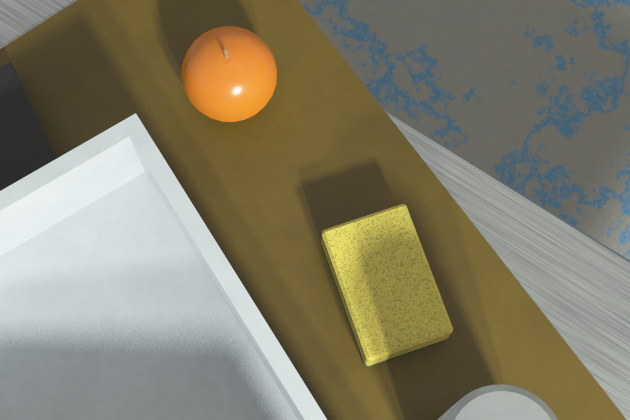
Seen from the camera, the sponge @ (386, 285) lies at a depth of 730mm.
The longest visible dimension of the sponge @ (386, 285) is 89mm.
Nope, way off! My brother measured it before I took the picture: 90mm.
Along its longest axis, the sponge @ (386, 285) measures 90mm.
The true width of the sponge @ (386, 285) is 59mm.
